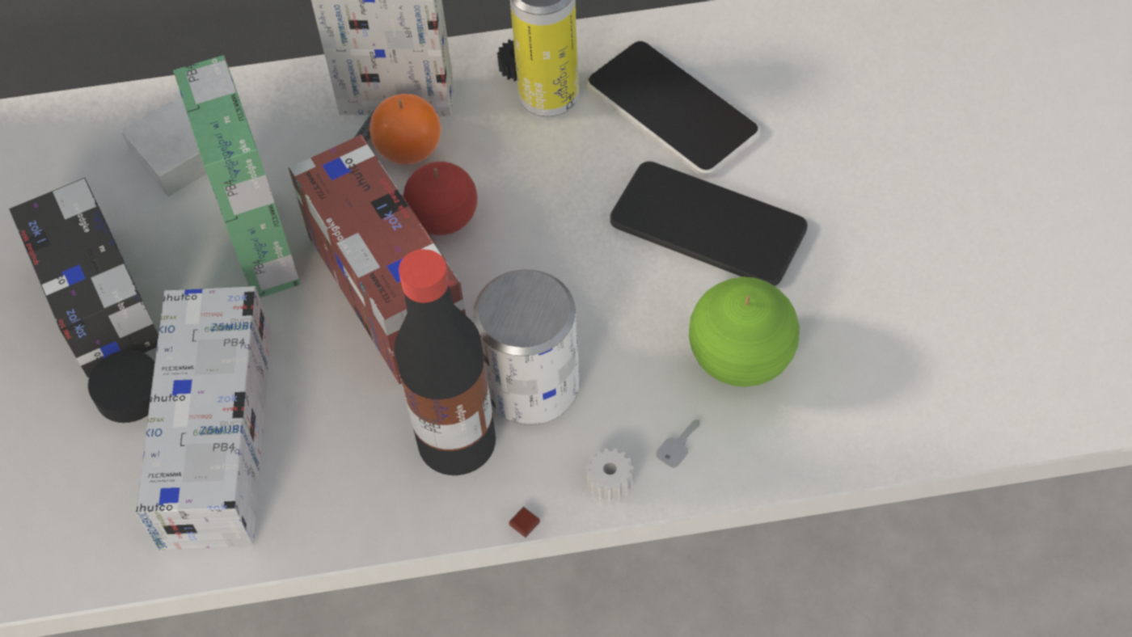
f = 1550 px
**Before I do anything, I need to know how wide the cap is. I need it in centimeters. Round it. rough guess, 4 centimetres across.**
5 centimetres.

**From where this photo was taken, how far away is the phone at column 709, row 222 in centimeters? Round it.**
127 centimetres.

